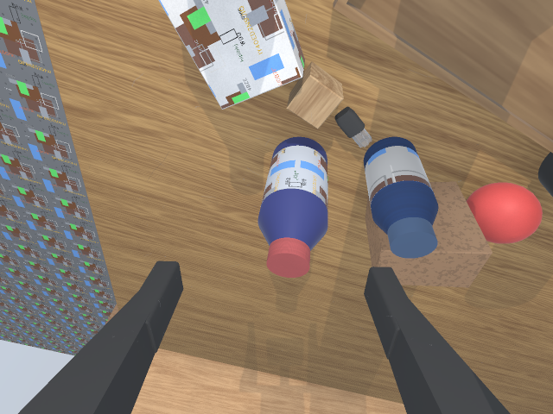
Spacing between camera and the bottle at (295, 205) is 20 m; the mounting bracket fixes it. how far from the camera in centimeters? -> 20 m can't be right. It looks like about 19.9 centimetres.
